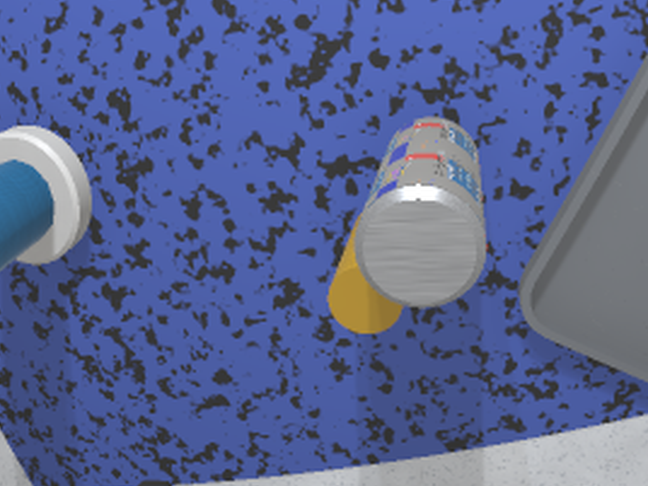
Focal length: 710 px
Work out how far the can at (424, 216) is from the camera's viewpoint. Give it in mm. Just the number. 272
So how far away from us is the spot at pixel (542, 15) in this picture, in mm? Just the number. 358
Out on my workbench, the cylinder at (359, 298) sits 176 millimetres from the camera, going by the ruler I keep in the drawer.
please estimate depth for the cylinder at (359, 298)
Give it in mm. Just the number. 176
